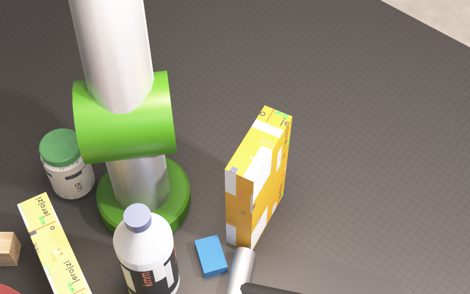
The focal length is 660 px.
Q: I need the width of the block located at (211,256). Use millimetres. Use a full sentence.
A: For the block located at (211,256), the width is 33 mm.
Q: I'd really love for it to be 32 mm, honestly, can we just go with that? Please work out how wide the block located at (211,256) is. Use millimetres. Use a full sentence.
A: The width of the block located at (211,256) is 33 mm.
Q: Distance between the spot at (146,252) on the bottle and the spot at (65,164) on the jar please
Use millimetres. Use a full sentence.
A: Measured in 3D, the distance from the spot at (146,252) on the bottle to the spot at (65,164) on the jar is 199 mm.
